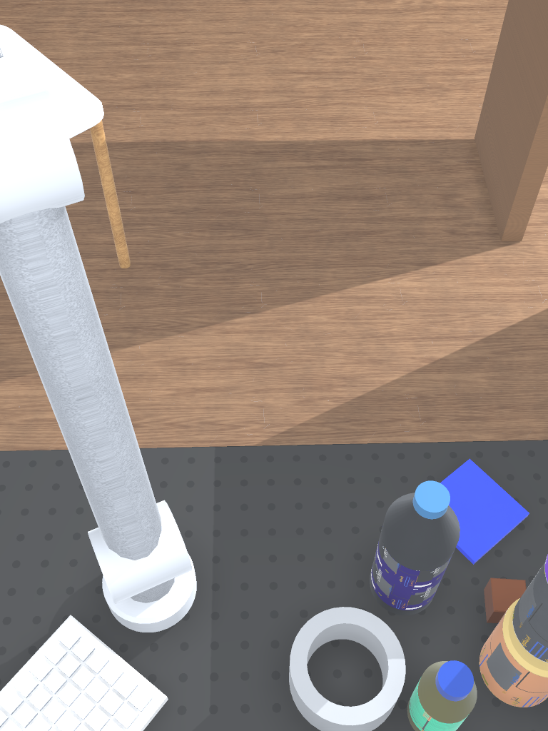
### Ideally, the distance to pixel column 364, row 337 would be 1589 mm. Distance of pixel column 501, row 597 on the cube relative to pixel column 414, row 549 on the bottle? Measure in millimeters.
My estimate is 154 mm.

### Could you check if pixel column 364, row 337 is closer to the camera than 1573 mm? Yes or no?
no

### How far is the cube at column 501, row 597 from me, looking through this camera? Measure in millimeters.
Approximately 822 mm.

